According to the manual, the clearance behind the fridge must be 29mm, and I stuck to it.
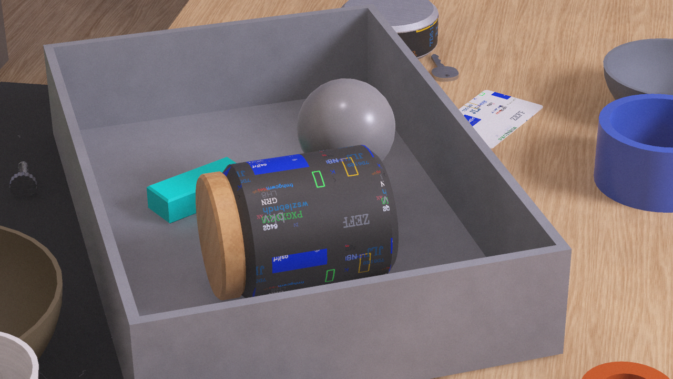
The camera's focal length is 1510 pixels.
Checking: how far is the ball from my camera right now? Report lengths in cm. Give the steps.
Actual size ≈ 6.5 cm
Endpoints: (299, 112), (395, 123)
Size in the image = √((395 − 299)² + (123 − 112)²) = 97 px
Depth = focal length × actual size ÷ size in the image = 1510 × 6.5 ÷ 97 = 101.2 cm
